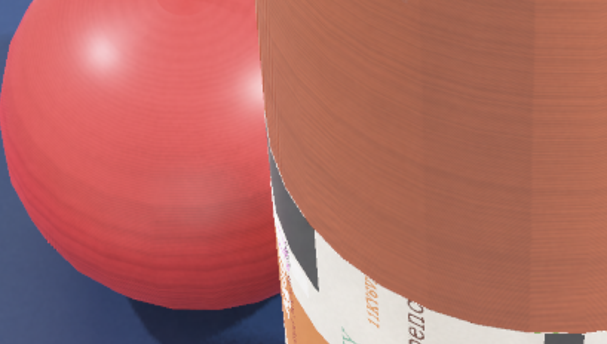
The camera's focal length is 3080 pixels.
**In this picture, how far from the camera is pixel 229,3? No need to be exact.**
about 58 centimetres

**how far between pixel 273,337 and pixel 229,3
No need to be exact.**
about 8 centimetres

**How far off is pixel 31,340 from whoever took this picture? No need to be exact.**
about 63 centimetres

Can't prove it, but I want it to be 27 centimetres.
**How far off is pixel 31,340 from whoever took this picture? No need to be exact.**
about 63 centimetres

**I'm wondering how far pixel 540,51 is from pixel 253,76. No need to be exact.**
about 20 centimetres

